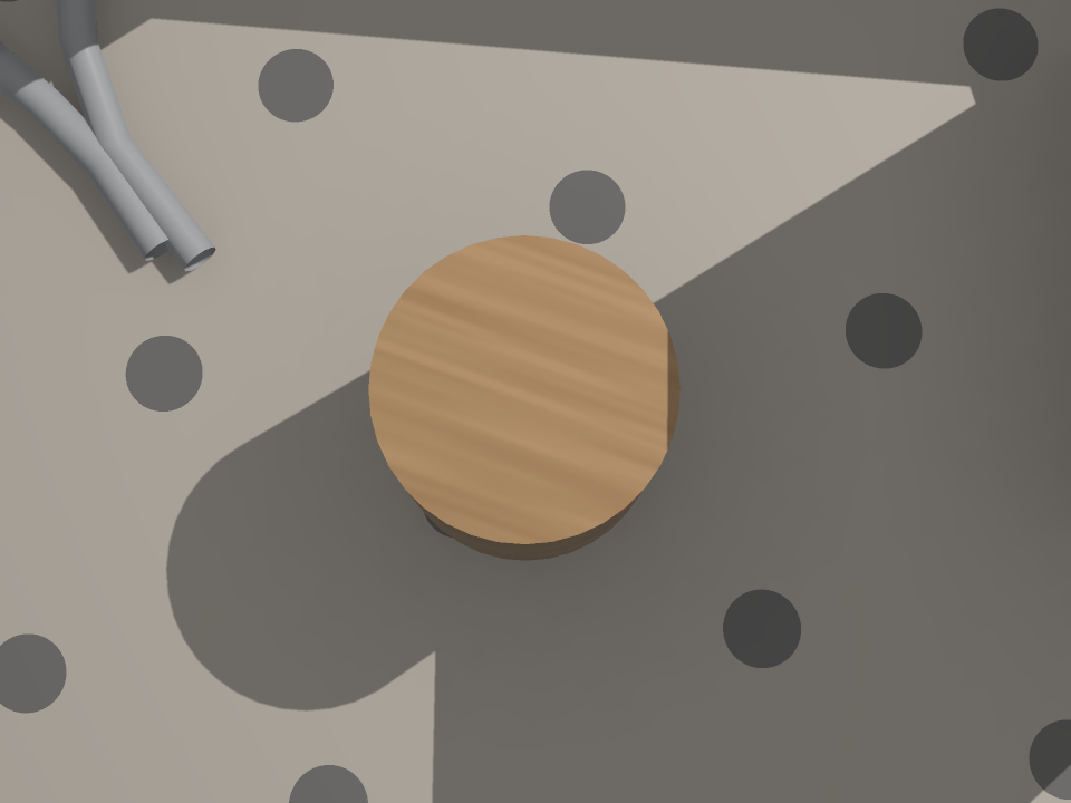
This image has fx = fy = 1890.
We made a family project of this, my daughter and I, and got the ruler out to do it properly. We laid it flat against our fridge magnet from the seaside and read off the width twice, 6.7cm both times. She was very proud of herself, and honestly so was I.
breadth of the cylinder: 4.6cm
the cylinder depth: 27.6cm
